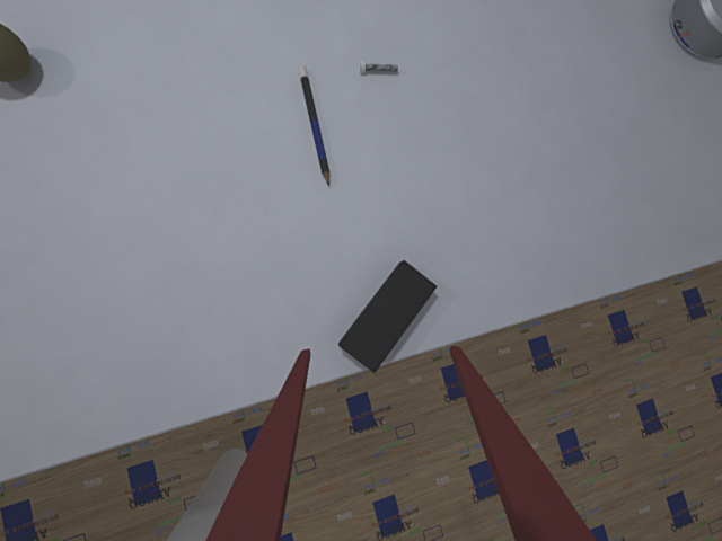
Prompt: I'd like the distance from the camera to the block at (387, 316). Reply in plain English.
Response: The block at (387, 316) sits 26.1 cm from the camera.

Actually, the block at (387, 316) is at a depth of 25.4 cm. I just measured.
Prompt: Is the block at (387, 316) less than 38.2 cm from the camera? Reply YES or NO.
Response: YES.

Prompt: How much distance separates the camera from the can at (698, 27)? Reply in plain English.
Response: The can at (698, 27) is at a depth of 31.8 cm.

